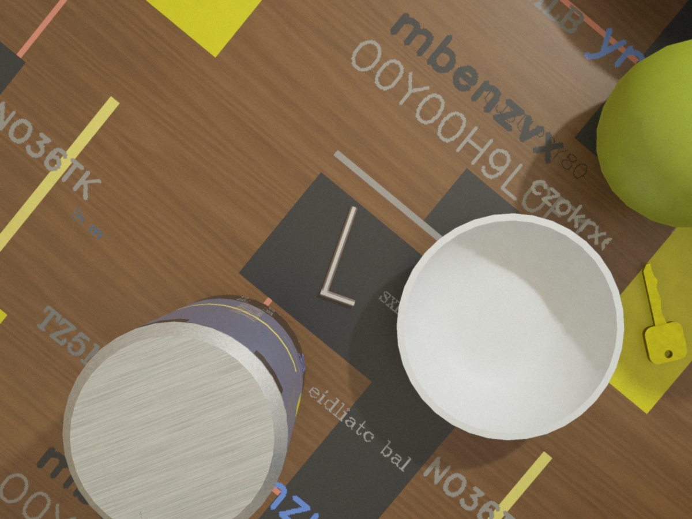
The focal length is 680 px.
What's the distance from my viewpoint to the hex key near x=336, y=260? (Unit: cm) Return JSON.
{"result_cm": 32.4}

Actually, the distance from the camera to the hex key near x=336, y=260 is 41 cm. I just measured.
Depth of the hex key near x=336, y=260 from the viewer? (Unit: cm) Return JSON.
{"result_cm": 41}

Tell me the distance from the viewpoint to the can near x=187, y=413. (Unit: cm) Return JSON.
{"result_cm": 27.6}

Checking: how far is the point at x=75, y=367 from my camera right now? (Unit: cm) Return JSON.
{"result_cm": 41.6}

